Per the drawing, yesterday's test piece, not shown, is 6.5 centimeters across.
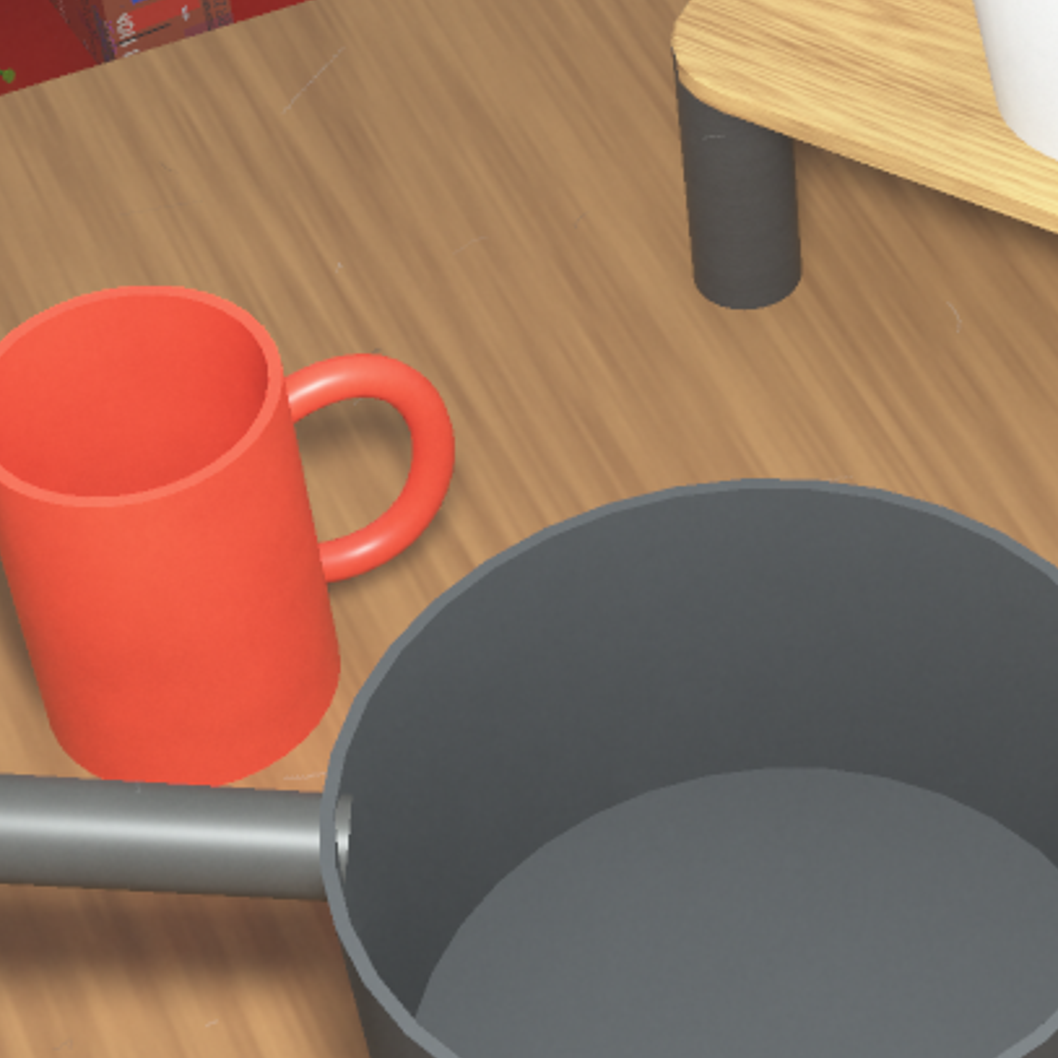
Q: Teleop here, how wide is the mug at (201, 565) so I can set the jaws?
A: 10.5 centimeters.
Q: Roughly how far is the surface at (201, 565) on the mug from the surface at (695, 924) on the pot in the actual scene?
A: 13.5 centimeters.
